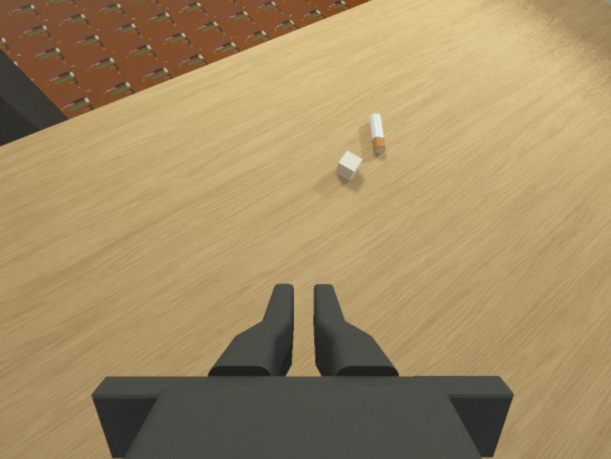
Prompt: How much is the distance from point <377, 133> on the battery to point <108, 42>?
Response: 2118 millimeters

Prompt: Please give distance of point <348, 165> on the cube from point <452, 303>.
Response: 232 millimeters

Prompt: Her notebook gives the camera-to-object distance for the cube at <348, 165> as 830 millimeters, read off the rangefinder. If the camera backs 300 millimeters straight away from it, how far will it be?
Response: 1130 millimeters

